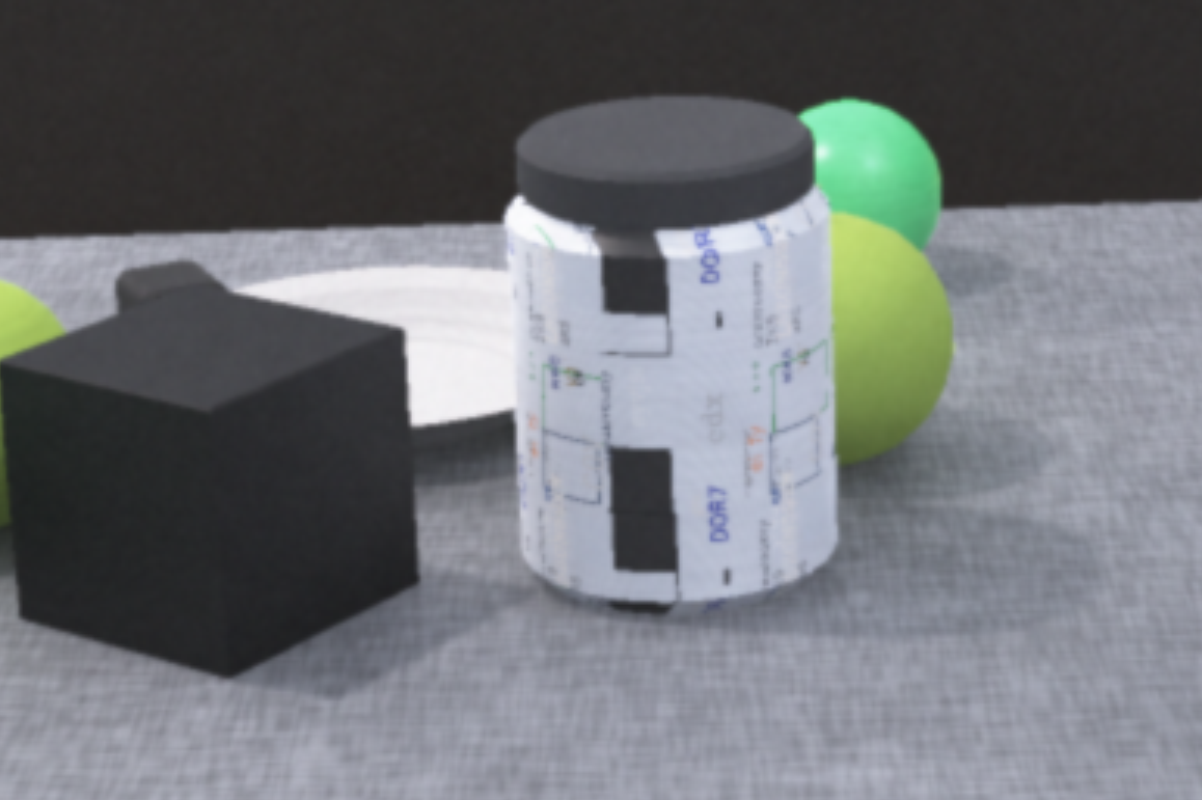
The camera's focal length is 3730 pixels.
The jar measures 7.9 cm across.
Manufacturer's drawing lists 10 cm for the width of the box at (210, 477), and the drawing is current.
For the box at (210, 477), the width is 10 cm.
